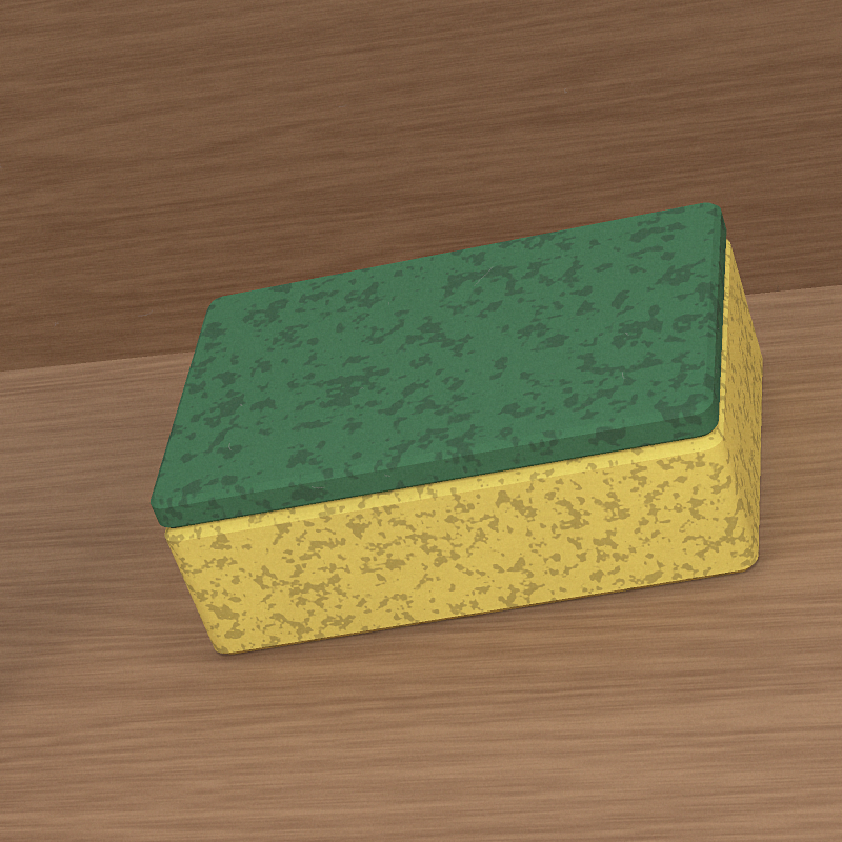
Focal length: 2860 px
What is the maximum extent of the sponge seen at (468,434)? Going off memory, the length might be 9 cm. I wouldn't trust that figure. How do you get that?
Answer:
Distance from the camera ≈ 47.7 cm
Edges: (153, 494), (761, 380)
Size in the image = √((761 − 153)² + (494 − 380)²) = 619 px
Actual size = distance from the camera × size in the image / focal length = 47.7 × 619 / 2860 = 10.3 cm
